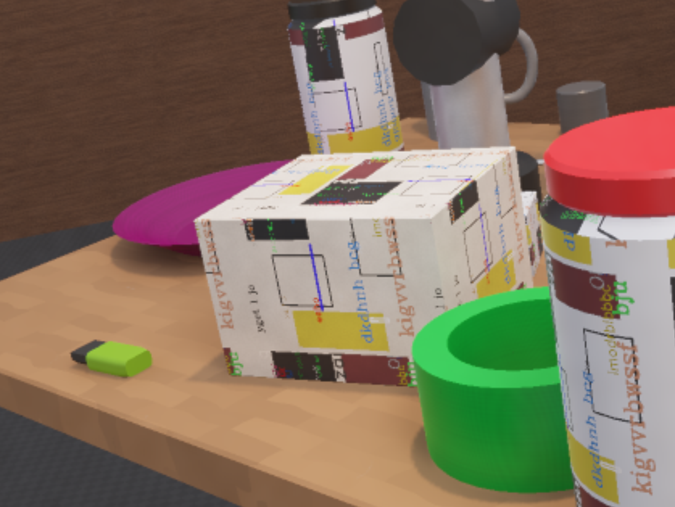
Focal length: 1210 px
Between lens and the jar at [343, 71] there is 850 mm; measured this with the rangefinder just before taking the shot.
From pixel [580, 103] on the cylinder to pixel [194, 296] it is 338 mm.
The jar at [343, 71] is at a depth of 850 mm.
